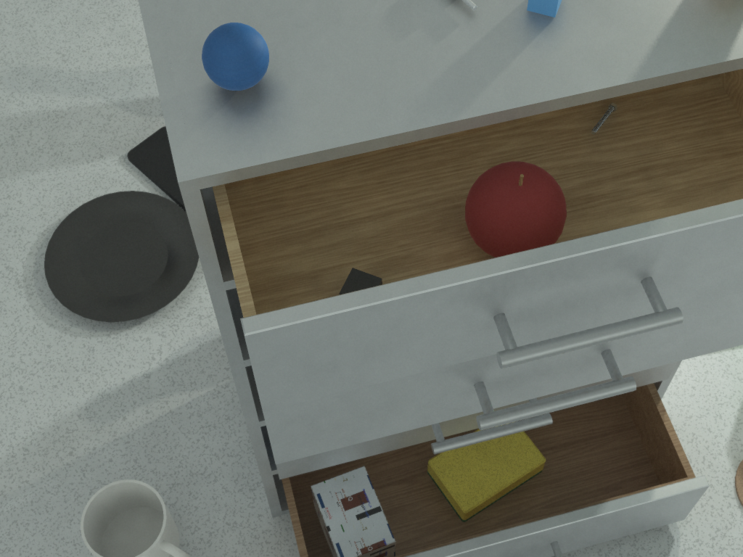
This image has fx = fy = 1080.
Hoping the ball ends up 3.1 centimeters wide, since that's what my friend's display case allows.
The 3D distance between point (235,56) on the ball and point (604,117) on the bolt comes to 31.6 centimeters.
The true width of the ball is 4.2 centimeters.
